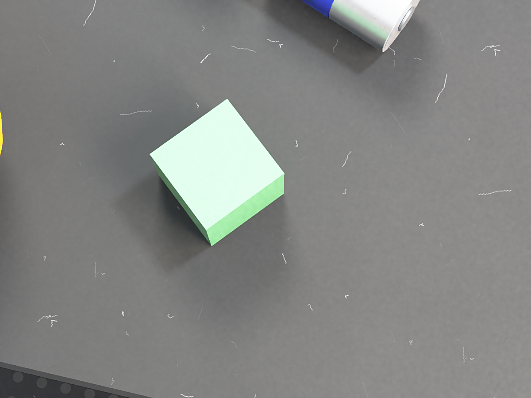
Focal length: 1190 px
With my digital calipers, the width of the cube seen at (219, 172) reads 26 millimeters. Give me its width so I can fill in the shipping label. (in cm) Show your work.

Physical span ≈ 2.6 cm, as given
No estimate is needed, so the answer is 2.6 cm.
